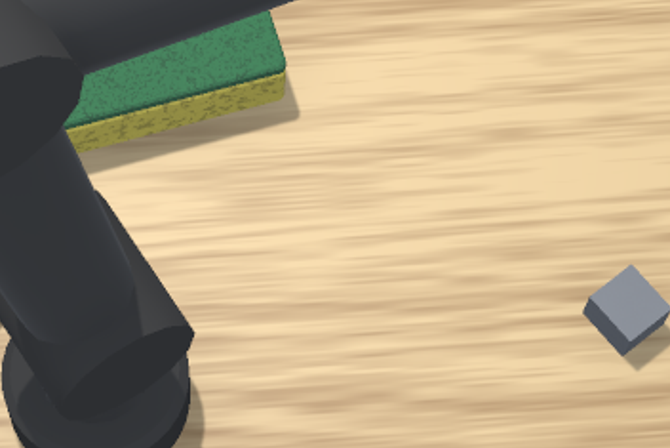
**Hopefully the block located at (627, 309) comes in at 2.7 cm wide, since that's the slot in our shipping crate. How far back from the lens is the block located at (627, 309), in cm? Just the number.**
89.8

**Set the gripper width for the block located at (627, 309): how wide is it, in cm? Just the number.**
2.8

